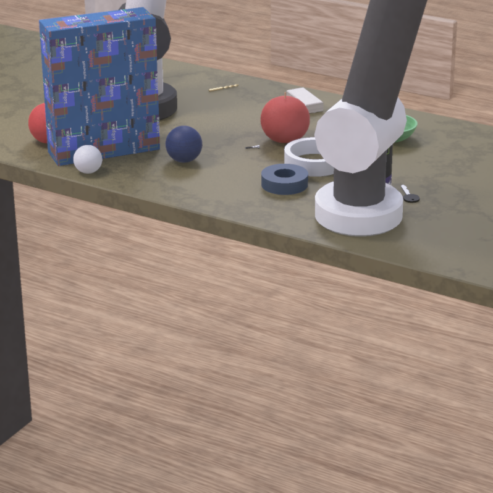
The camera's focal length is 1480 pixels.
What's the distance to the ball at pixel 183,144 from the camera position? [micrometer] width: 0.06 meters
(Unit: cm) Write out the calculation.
Actual span: about 6.0 cm (as stated)
Edge pixels: (165, 143), (202, 143)
Span in pixels = 202 - 165 = 37 px
Distance from the camera = focal length * actual span / span in pixels = 1480 * 6.0 / 37 = 240.0 cm
